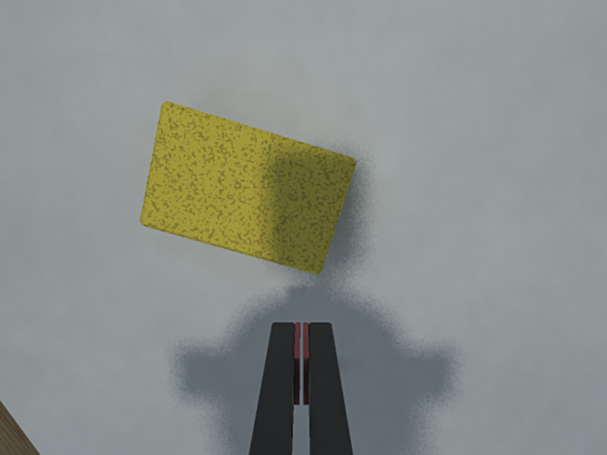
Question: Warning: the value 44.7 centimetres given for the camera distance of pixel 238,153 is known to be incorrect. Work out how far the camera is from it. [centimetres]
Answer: 15 centimetres

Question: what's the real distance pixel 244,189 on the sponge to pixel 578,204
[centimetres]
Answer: 17.7 centimetres

